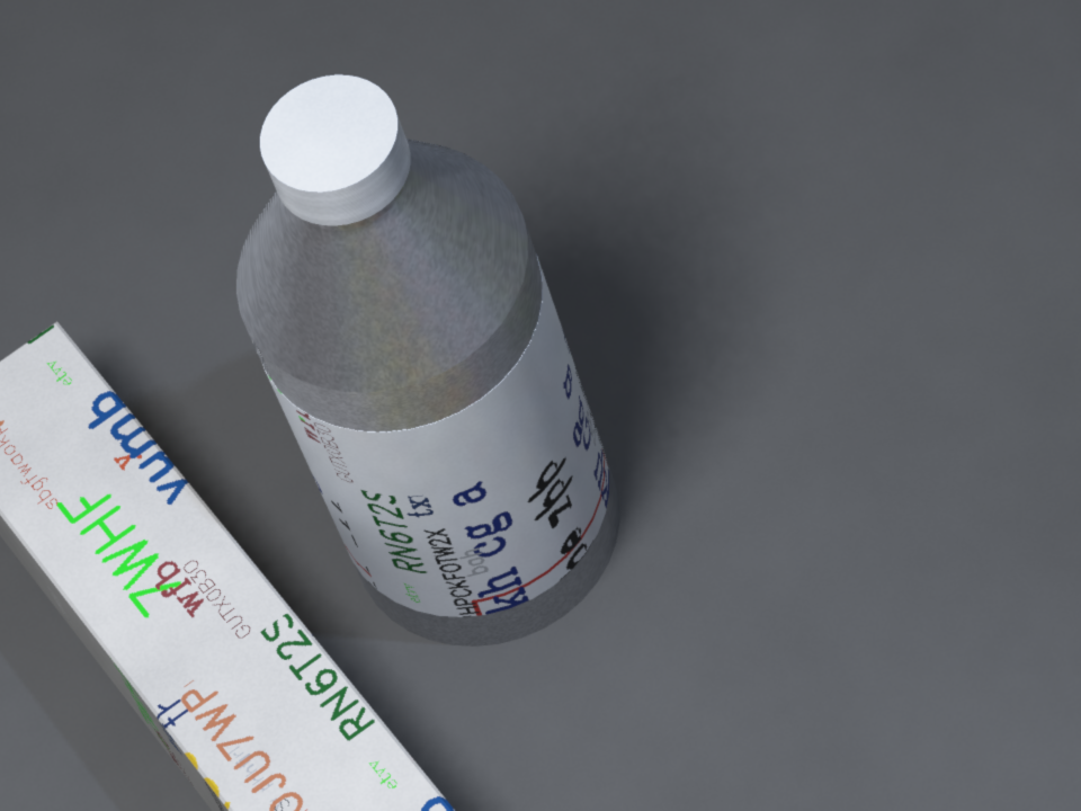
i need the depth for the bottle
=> Its depth is about 950 millimeters.
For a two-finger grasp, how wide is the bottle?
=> Just about 65 millimeters.
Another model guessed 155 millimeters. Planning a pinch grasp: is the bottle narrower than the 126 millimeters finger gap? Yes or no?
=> yes
